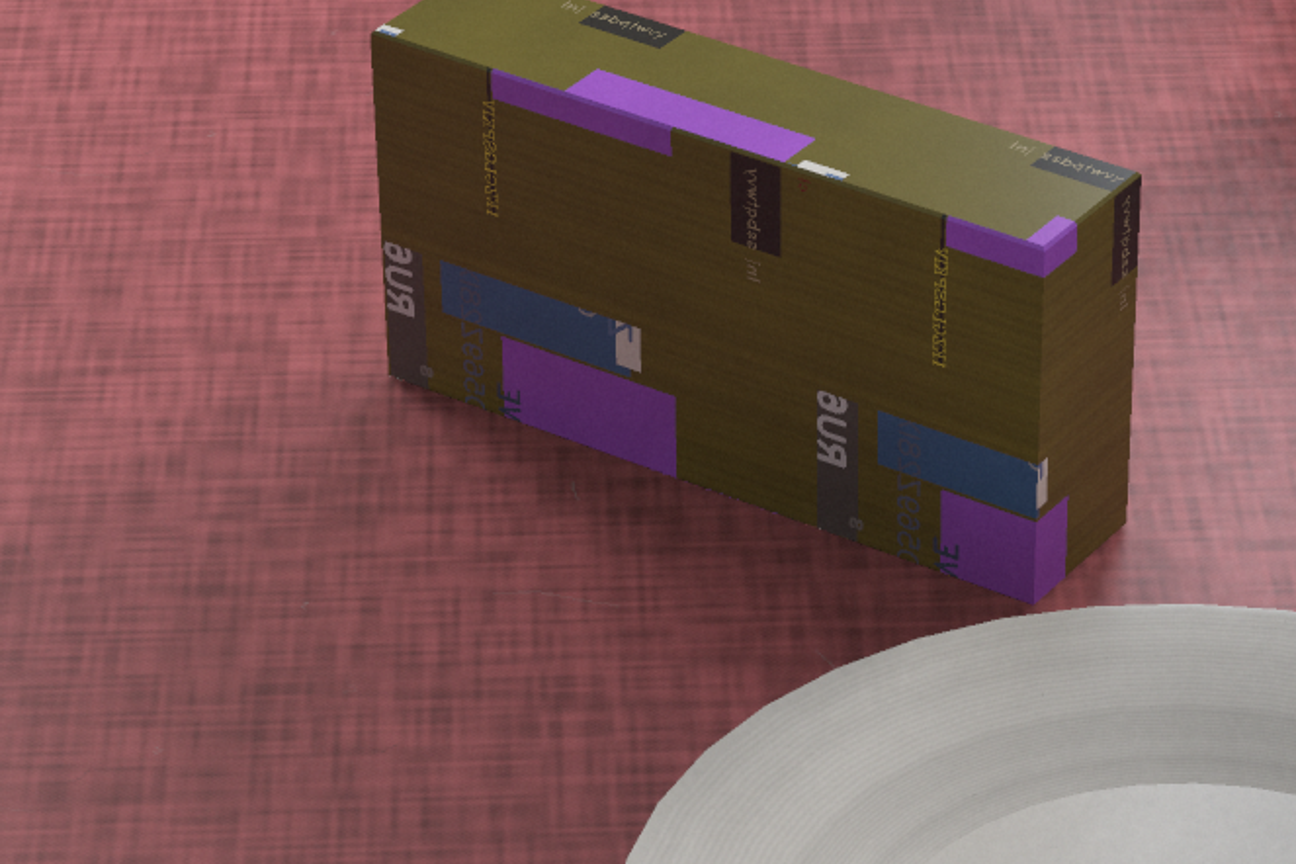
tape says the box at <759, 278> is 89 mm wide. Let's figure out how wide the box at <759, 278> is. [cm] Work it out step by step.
Physical span ≈ 8.9 cm (your figure)
So the width is 8.9 cm.
